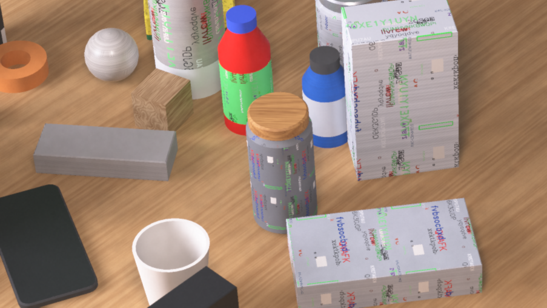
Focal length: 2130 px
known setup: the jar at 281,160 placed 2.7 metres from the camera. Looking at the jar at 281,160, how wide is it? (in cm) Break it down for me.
Distance ≈ 270.0 cm (from the question)
Edges: (249, 165), (314, 160)
Apparent size = √((314 - 249)² + (165 - 160)²) = 65 px
True size = distance · apparent size / focal length = 270.0 · 65 / 2130 = 8.2 cm
